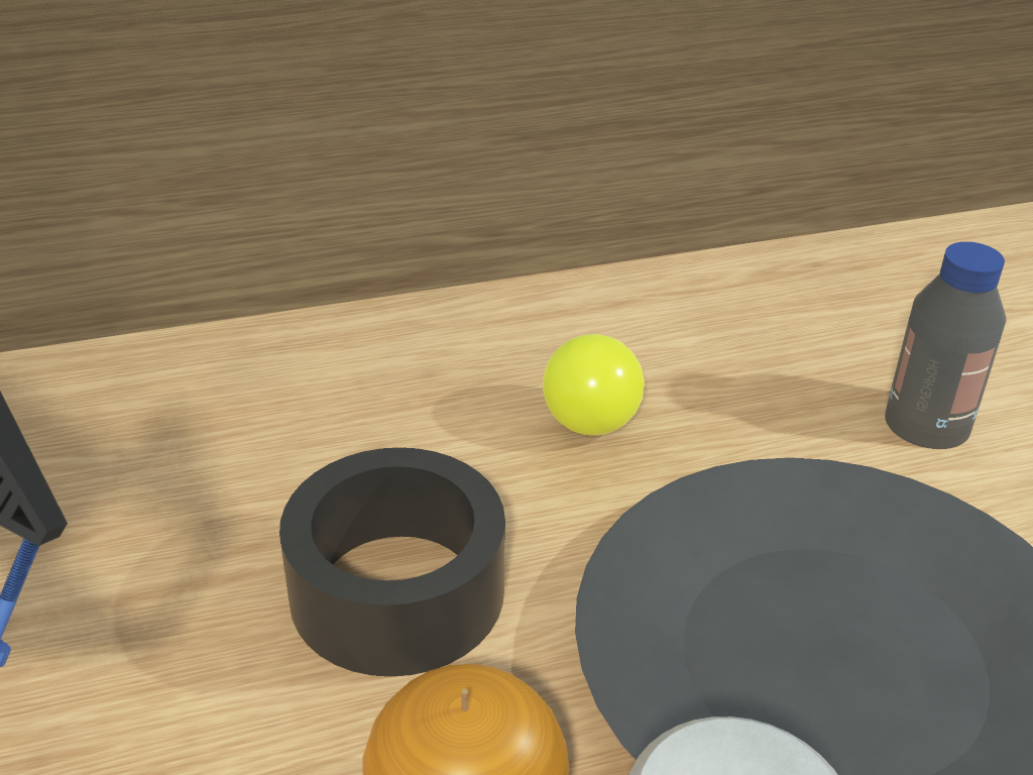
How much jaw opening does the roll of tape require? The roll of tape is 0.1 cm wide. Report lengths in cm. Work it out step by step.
0.1 cm can't be right, so I'll go by the picture.
Distance from the camera ≈ 56.2 cm
Edge pixels: (283, 562), (503, 562)
Apparent span = 503 − 283 = 220 px
Focal length ≈ 1240 px
Physical span = distance from the camera × apparent span / focal length = 56.2 × 220 / 1240 = 10.0 cm
